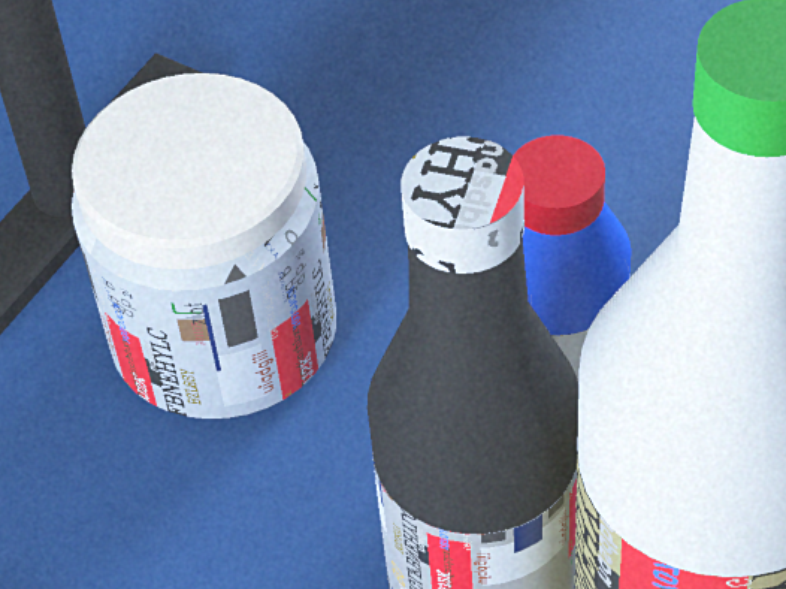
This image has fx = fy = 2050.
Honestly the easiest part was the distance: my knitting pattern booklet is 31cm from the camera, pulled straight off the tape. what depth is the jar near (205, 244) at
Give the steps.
Physical span ≈ 12.3 cm
Edge pixels: (173, 77), (235, 415)
Apparent span = √((235 − 173)² + (415 − 77)²) = 344 px
Depth = focal length × physical span ÷ apparent span = 2050 × 12.3 ÷ 344 = 73.3 cm
